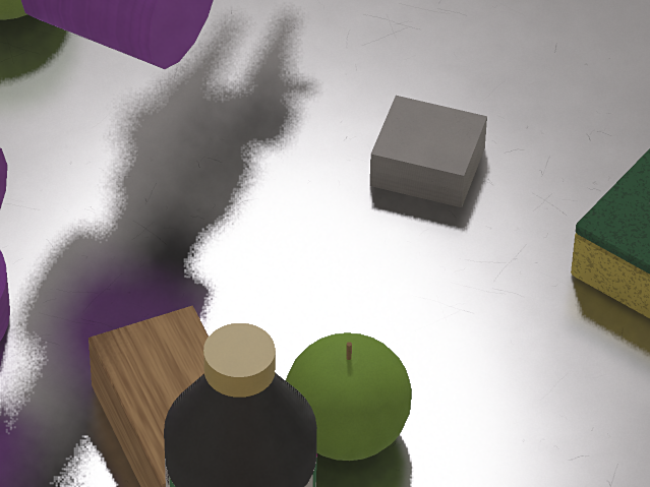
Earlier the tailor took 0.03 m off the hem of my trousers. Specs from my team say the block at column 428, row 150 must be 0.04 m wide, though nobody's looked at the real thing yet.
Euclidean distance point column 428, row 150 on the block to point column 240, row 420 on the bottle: 0.32 m
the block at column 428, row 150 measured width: 0.05 m
